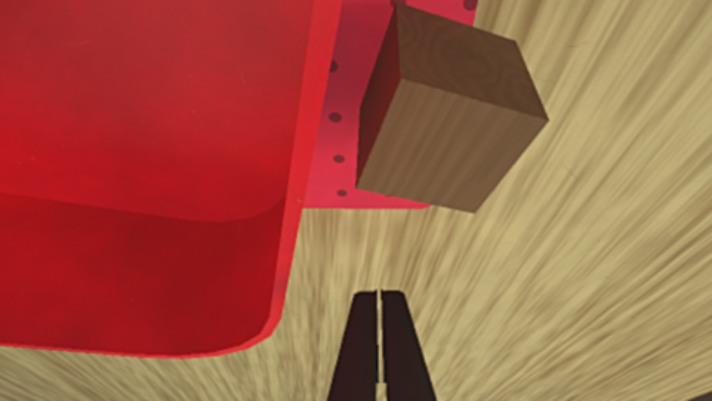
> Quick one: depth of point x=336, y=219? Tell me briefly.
In camera coordinates, point x=336, y=219 has a depth of 239 mm.
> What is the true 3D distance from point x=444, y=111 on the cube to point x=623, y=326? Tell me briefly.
Point x=444, y=111 on the cube and point x=623, y=326 are 333 mm apart.
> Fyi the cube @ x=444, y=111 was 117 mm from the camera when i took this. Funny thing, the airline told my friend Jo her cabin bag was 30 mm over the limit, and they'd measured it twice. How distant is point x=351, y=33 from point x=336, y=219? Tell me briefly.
The 3D distance between point x=336, y=219 and point x=351, y=33 comes to 115 mm.
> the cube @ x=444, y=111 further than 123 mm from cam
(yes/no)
No
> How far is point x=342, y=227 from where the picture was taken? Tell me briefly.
The z-distance from the camera to point x=342, y=227 is 244 mm.
